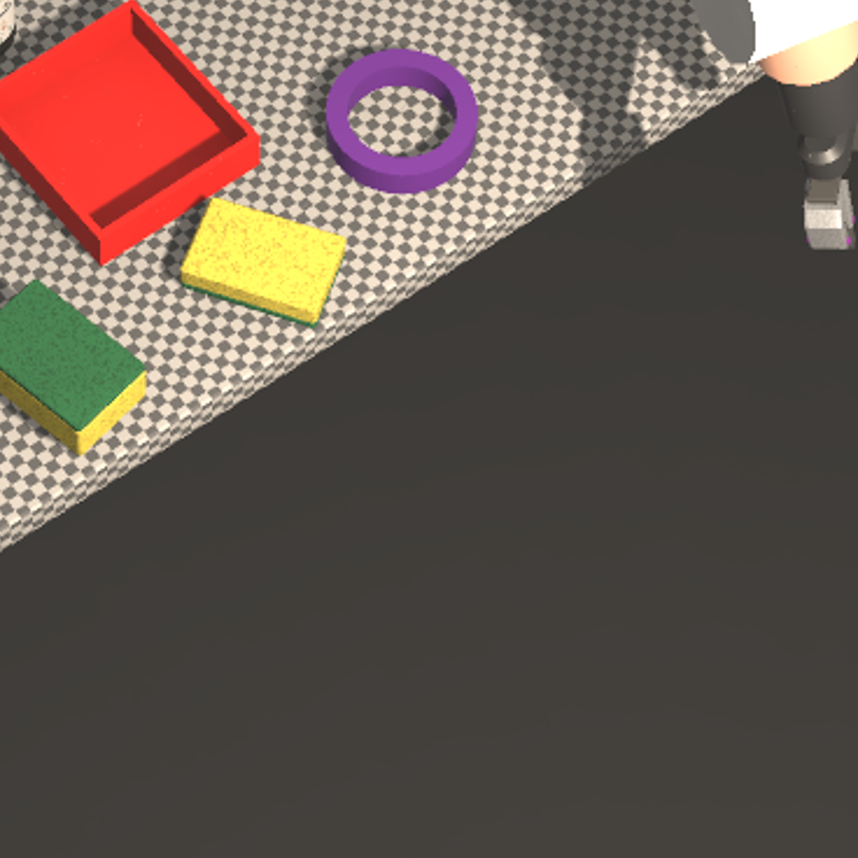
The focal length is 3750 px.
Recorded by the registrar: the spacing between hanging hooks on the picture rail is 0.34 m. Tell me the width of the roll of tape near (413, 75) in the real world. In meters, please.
0.1 m
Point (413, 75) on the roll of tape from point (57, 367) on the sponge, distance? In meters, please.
0.35 m
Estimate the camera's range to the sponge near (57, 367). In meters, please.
2.47 m
